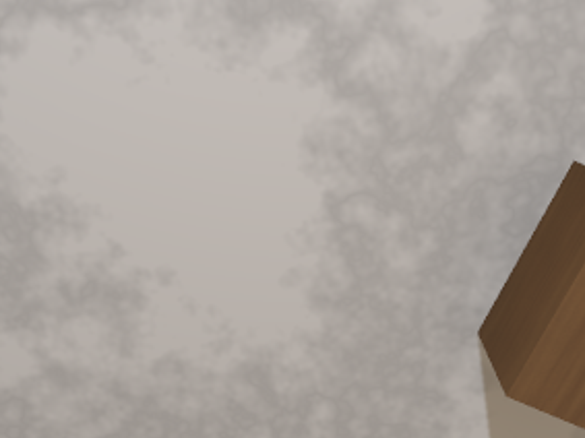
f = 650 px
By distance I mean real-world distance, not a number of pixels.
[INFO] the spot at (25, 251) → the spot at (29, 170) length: 2.9 centimeters
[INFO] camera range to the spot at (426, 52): 19.8 centimeters
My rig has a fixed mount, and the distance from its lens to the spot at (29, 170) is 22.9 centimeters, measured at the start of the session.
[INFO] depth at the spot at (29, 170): 22.9 centimeters
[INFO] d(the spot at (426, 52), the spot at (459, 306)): 9.2 centimeters
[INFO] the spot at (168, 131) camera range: 22.1 centimeters
